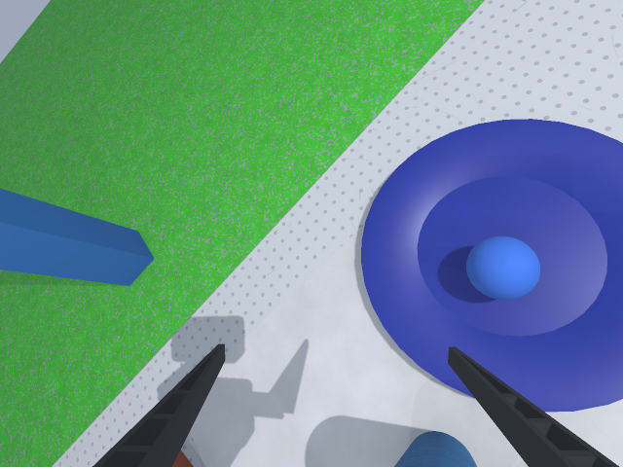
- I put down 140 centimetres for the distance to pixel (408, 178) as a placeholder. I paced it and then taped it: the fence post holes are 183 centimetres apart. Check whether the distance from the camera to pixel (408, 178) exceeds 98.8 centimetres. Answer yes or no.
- no
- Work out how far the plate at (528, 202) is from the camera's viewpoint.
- 27.1 centimetres
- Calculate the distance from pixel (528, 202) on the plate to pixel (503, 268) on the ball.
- 8.7 centimetres
